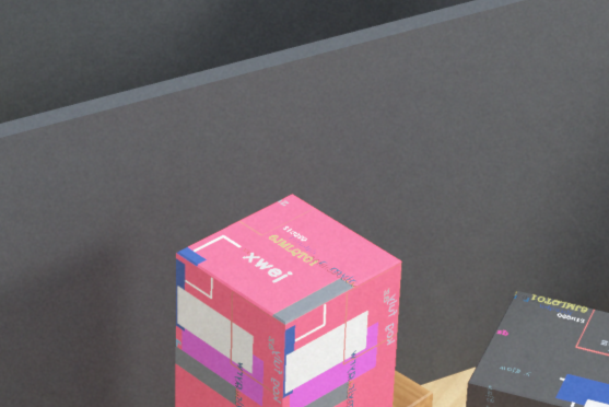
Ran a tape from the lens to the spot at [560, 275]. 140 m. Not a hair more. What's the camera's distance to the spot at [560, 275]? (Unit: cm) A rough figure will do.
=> That 140 m doesn't fit this picture. I'd estimate 138 centimeters.
